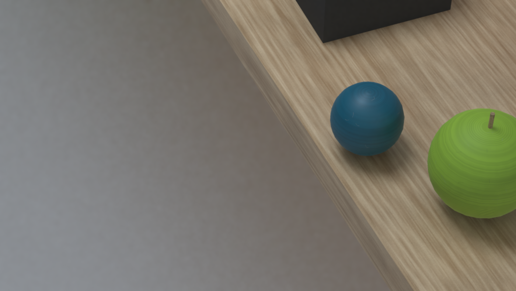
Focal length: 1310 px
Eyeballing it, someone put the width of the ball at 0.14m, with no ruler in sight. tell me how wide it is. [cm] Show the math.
Distance: about 74.9 cm
Edges: (334, 102), (400, 135)
Apparent size = sqrt((400 - 334)^2 + (135 - 102)^2) = 74 px
Physical size = distance * apparent size / focal length = 74.9 * 74 / 1310 = 4.2 cm
